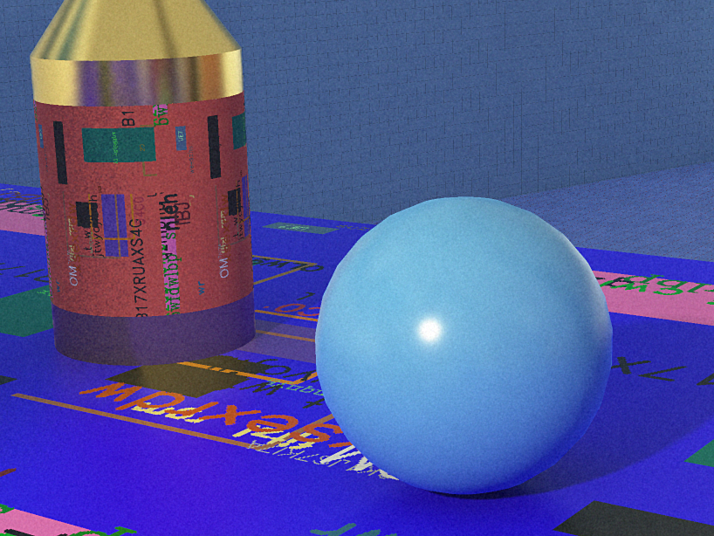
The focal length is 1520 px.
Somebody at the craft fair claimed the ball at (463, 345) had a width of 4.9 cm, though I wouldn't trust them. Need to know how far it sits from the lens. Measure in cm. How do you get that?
Real size ≈ 6.4 cm
Edge pixels: (315, 346), (612, 346)
Size in pixels = 612 - 315 = 297 px
Depth = focal length · real size / size in pixels = 1520 · 6.4 / 297 = 32.8 cm
